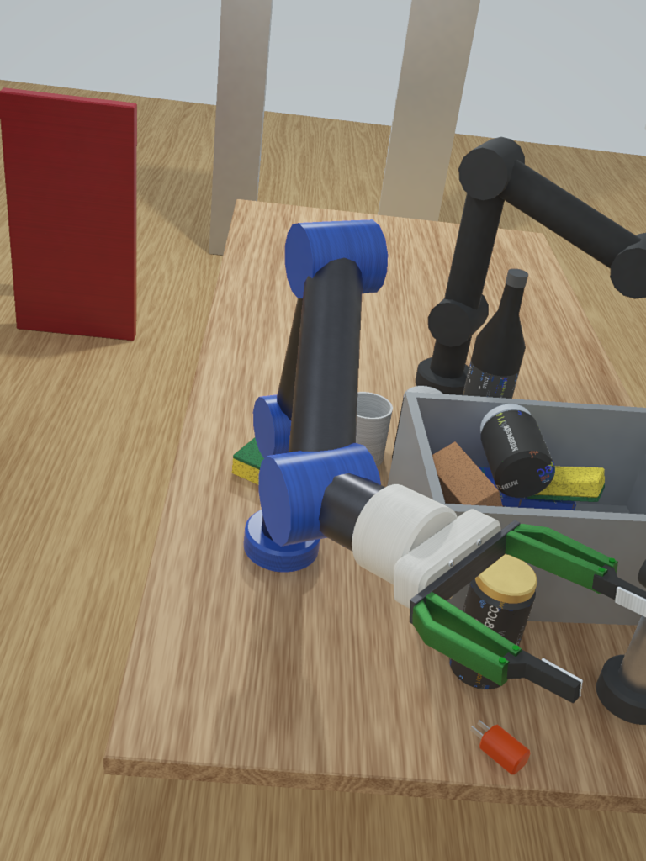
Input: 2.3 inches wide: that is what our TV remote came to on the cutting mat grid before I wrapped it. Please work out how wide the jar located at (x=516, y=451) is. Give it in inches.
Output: 2.9 inches
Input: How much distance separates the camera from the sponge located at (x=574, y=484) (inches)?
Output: 46.7 inches
